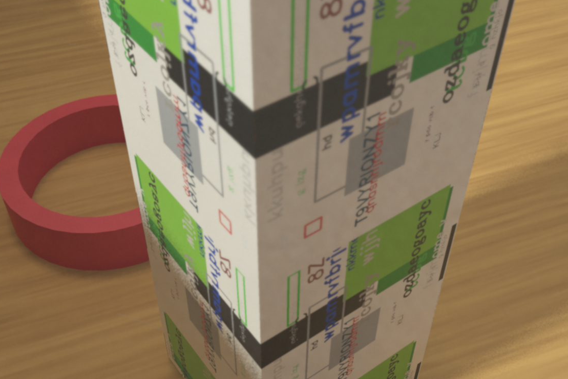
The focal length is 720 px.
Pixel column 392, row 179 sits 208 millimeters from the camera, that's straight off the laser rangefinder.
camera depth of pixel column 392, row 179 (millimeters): 208
